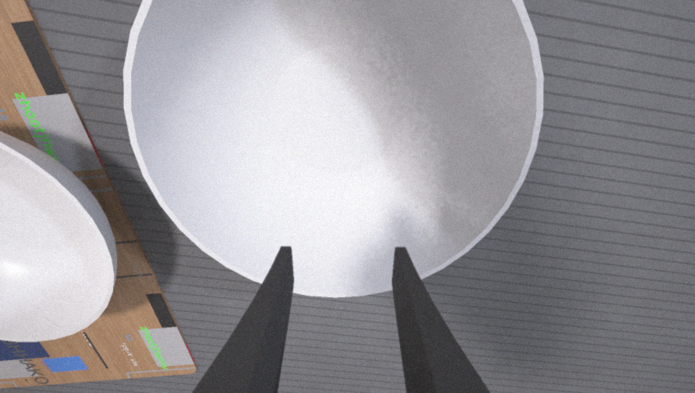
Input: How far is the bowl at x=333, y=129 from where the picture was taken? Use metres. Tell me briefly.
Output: Approximately 0.215 m.
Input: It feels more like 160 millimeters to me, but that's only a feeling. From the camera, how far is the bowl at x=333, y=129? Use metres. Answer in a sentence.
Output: Its depth is about 0.215 m.
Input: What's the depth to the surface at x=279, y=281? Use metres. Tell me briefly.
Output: About 0.067 m.
